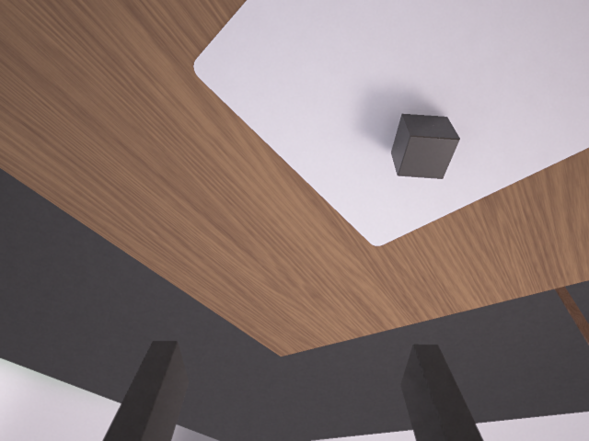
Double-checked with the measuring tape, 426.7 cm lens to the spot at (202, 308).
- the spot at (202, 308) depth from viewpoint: 426.7 cm
